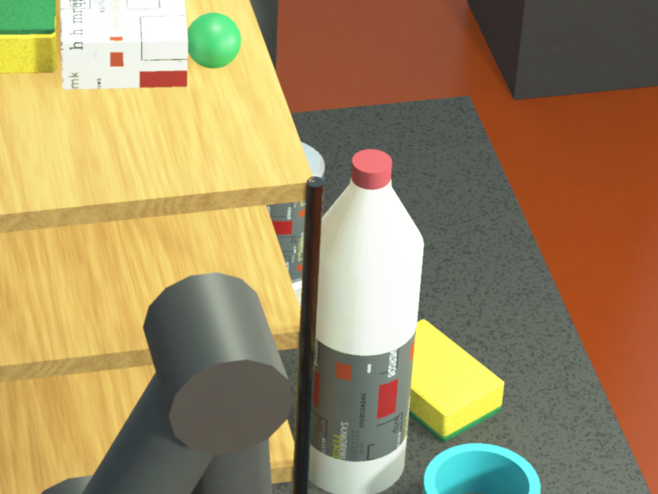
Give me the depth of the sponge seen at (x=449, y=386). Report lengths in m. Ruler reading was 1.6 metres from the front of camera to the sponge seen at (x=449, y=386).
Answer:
The depth is 1.6 metres.
